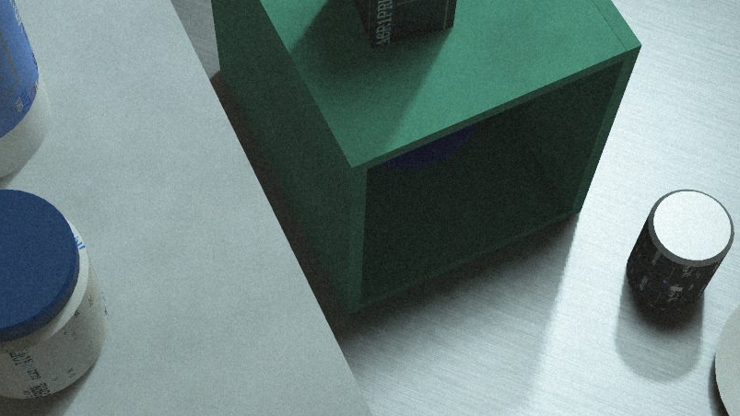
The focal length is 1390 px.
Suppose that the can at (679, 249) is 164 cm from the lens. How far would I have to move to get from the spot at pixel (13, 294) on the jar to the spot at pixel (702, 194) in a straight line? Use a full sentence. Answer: The spot at pixel (13, 294) on the jar and the spot at pixel (702, 194) are 99.2 cm apart.
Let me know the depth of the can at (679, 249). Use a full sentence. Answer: The camera sees the can at (679, 249) at a depth of 164 cm.
